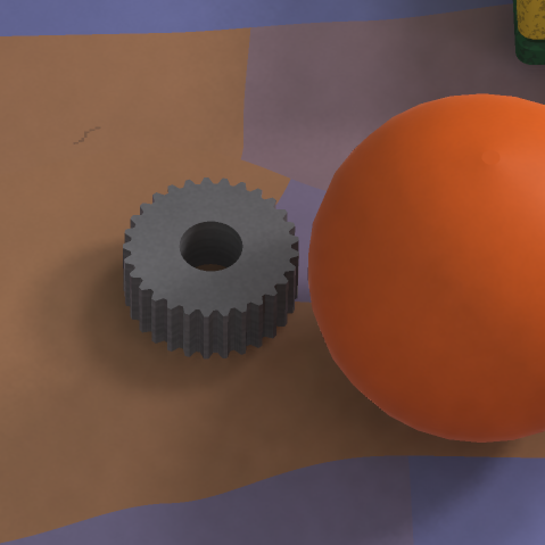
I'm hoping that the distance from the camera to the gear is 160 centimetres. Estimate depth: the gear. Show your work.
True size ≈ 2.9 cm
Opposite edges: (123, 268), (297, 268)
Size in pixels = 297 - 123 = 174 px
Focal length ≈ 4380 px
Depth = focal length * true size / size in pixels = 4380 * 2.9 / 174 = 73.0 cm
